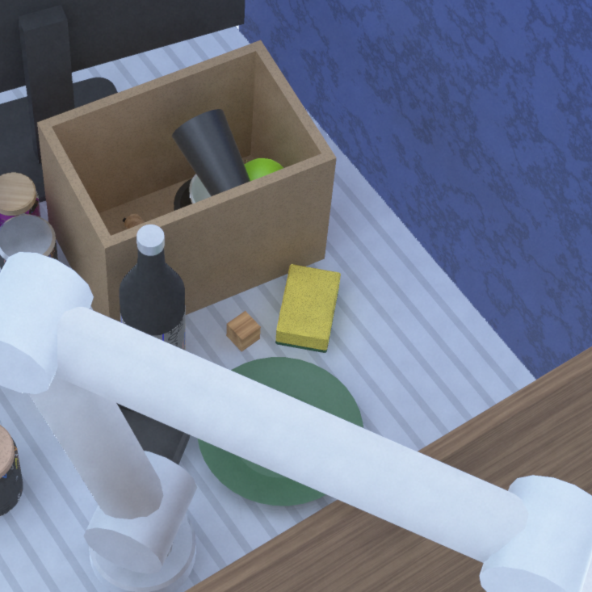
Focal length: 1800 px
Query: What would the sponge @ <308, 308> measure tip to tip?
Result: It's about 0.11 m long.
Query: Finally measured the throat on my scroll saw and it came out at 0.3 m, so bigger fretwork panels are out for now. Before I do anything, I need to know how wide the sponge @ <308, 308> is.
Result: My estimate is 0.06 m.
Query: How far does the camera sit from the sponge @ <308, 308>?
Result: 2.23 m or so.
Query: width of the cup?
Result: Somewhere near 0.06 m.
